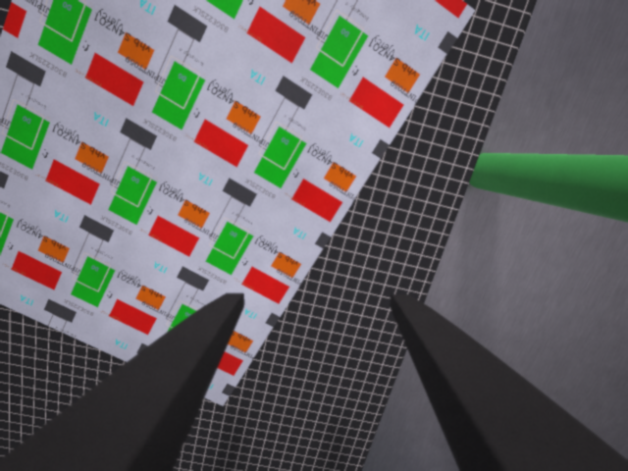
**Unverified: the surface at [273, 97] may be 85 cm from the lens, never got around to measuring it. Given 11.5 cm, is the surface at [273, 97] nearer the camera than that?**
No

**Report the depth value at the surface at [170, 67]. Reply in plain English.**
The z-distance from the camera to the surface at [170, 67] is 17.5 cm.

